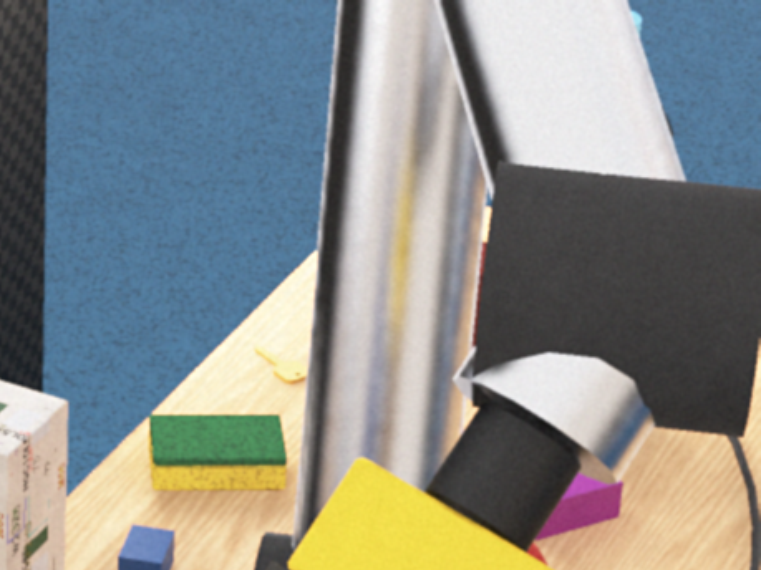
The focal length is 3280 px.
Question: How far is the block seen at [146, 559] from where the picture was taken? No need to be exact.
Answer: 207 centimetres

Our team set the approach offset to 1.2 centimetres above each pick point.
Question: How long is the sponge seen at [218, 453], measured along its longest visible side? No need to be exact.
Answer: 9 centimetres

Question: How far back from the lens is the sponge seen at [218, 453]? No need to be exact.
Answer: 218 centimetres

